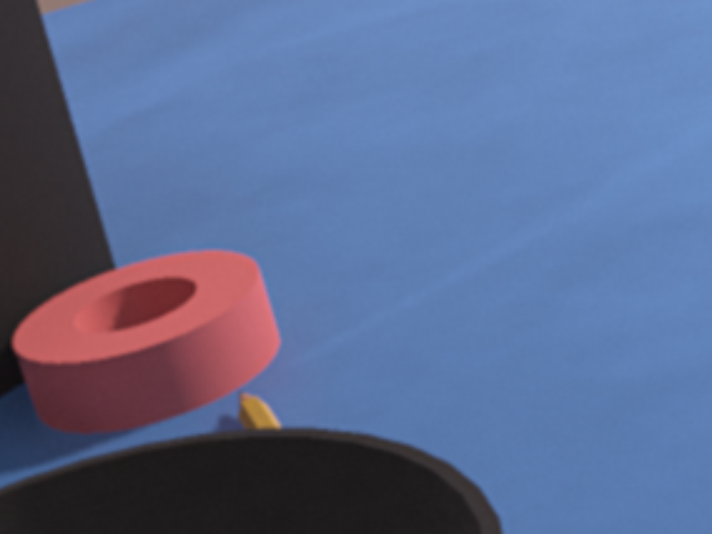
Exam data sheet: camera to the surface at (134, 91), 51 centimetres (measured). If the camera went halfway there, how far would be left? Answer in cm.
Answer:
That would be 25.5 centimetres.
